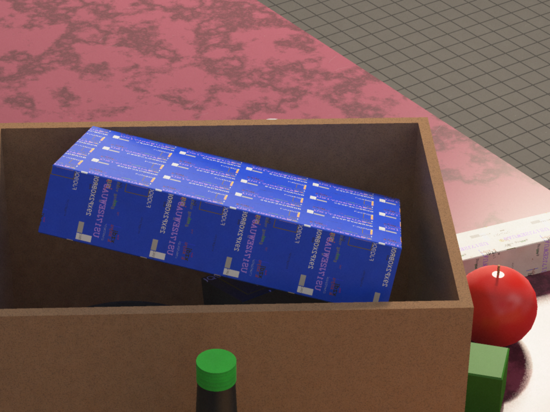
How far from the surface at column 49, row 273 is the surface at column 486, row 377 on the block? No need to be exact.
0.4 meters
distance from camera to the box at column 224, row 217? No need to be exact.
1.5 meters
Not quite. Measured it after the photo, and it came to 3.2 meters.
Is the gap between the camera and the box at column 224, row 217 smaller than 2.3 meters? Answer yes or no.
no
